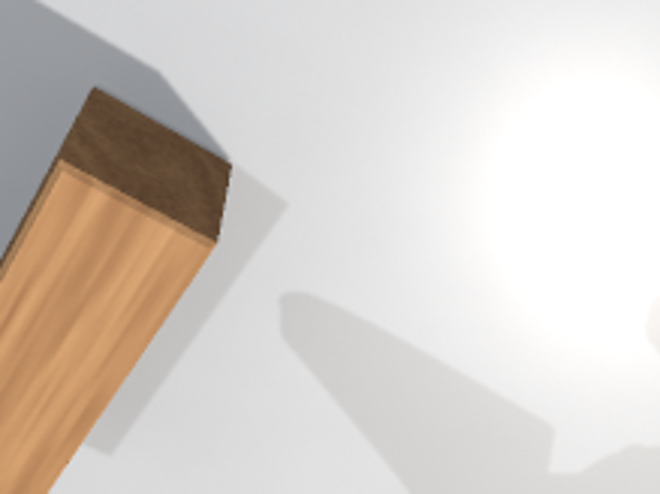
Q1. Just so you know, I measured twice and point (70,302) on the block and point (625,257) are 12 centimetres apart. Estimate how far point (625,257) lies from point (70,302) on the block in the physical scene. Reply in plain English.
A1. I get 12 centimetres.

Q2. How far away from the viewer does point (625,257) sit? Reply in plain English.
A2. The depth is 24 centimetres.

